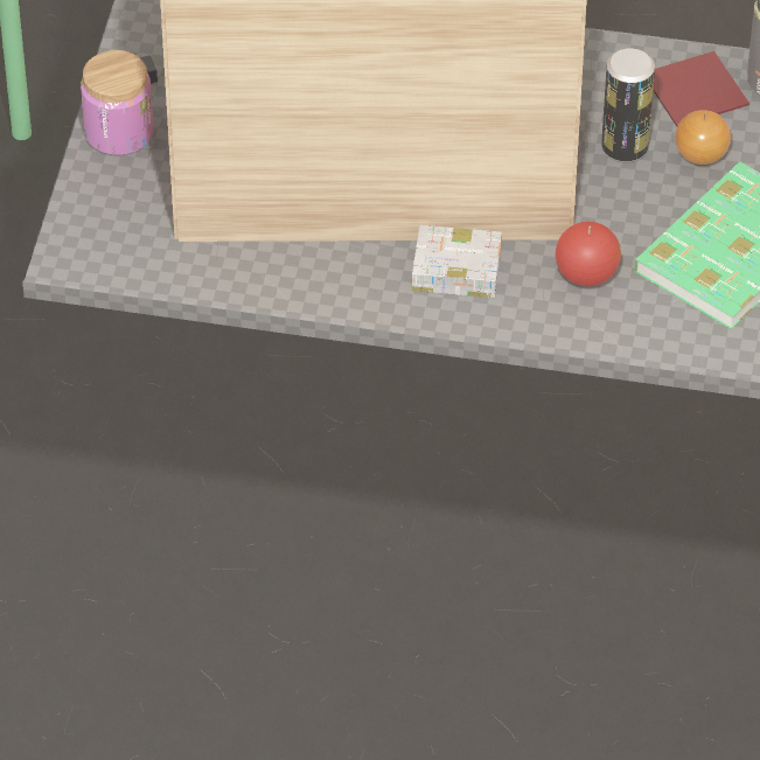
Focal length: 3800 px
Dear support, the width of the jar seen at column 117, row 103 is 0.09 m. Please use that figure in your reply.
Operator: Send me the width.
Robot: 0.09 m
